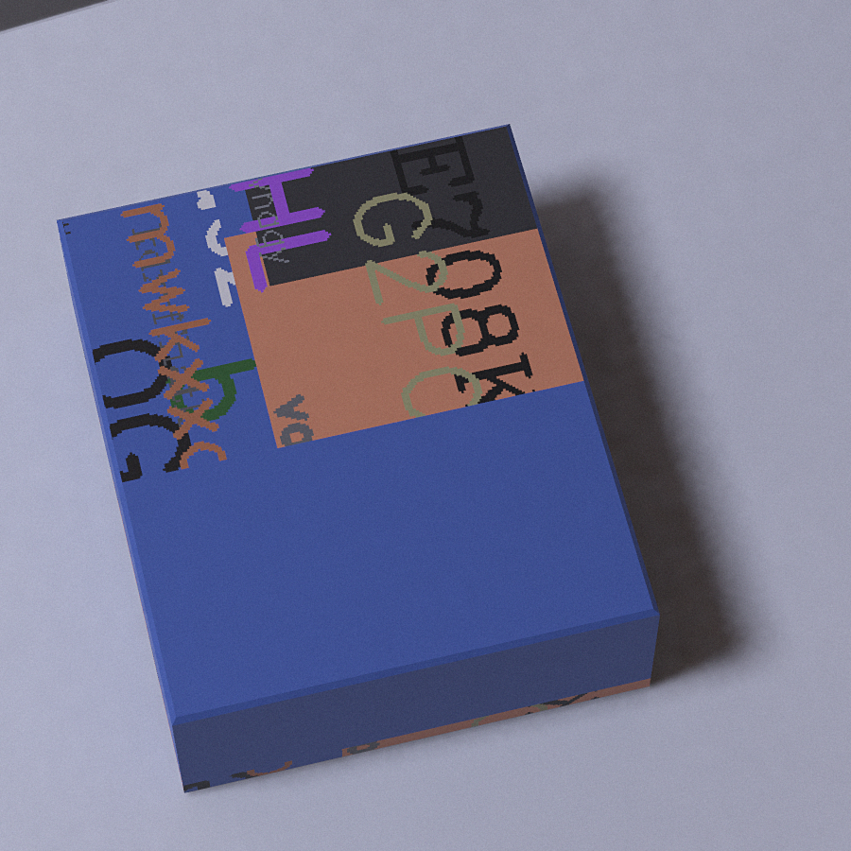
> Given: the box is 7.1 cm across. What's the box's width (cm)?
7.1 cm
